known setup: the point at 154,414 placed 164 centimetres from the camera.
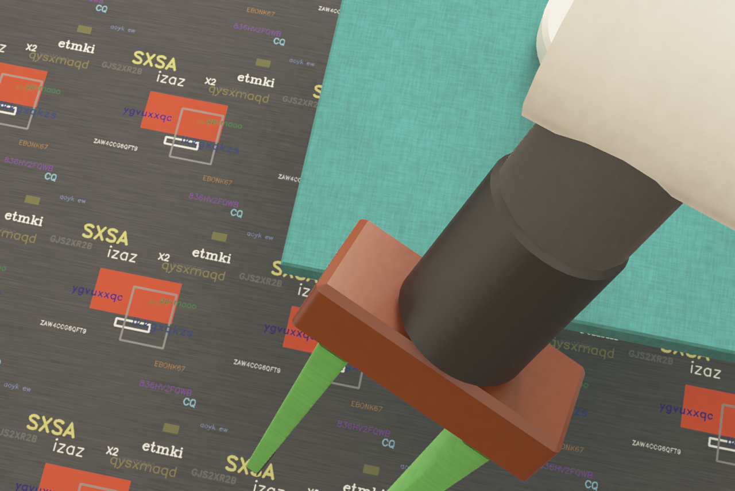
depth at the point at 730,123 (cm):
31
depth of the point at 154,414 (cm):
164
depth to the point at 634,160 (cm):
34
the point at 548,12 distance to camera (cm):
81
